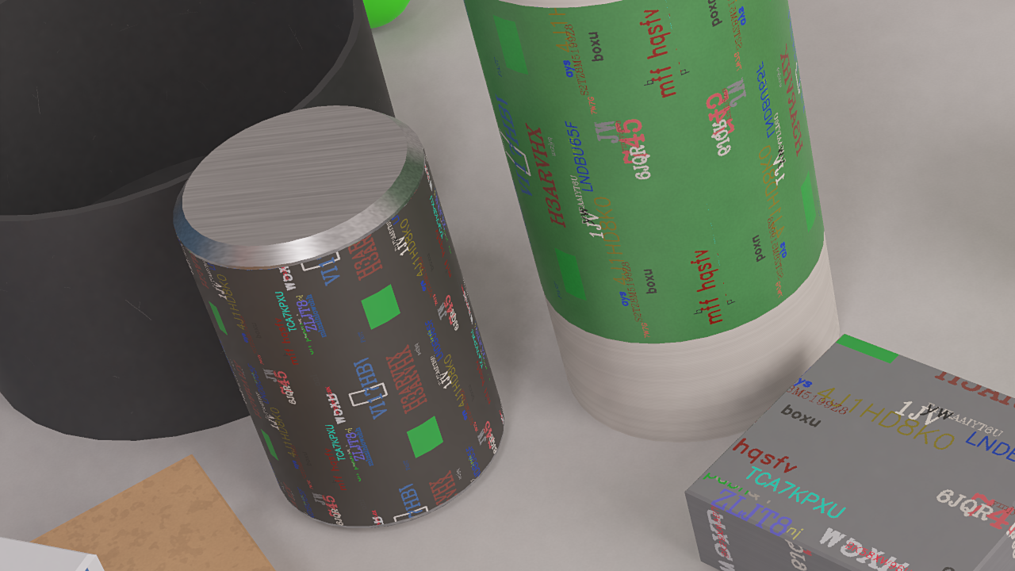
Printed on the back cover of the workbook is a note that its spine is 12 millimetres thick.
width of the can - 72 millimetres
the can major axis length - 126 millimetres
